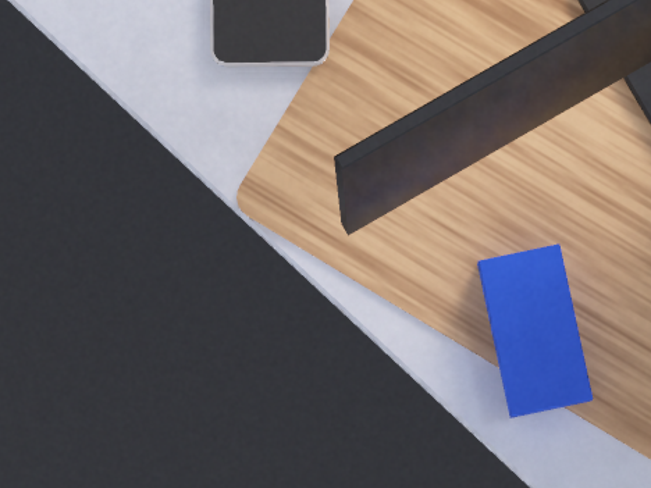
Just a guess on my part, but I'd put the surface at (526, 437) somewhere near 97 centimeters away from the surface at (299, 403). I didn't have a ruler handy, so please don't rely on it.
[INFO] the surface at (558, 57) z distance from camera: 233 centimeters.
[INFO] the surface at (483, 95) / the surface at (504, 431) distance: 50 centimeters.
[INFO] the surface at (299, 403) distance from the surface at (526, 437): 90 centimeters.
